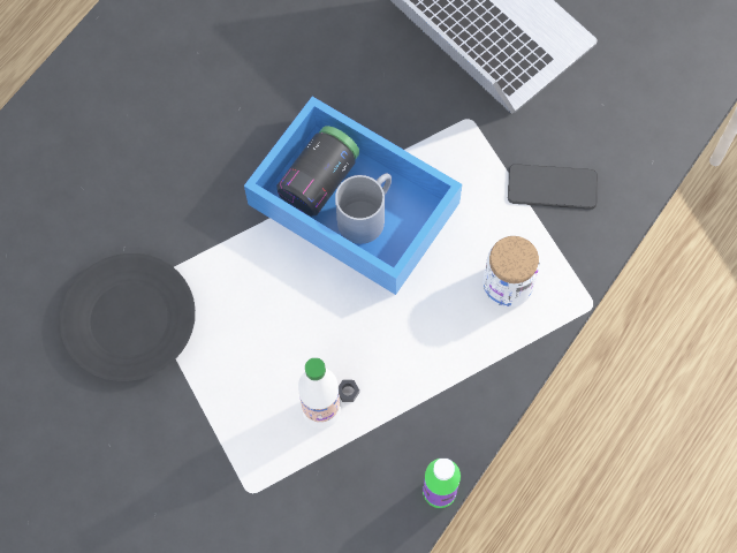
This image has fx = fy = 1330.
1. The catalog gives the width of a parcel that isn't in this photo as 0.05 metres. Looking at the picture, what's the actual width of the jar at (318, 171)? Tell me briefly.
Probably around 0.08 metres.
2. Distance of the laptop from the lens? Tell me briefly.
It's 2.37 metres away.
